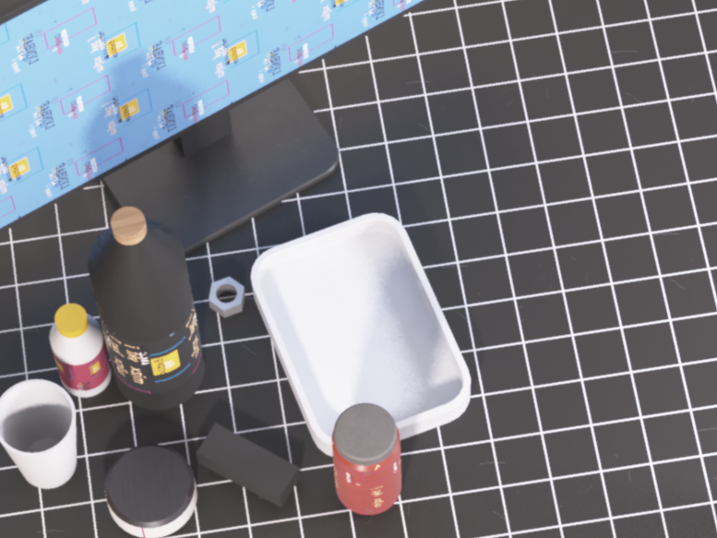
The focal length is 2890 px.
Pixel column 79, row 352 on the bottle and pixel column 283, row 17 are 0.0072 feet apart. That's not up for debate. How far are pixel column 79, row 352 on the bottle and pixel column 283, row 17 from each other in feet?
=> It looks closer to 1.2 feet, so I'd double-check that 0.0072 feet.
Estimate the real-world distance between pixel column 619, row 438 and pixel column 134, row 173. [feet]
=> 1.8 feet
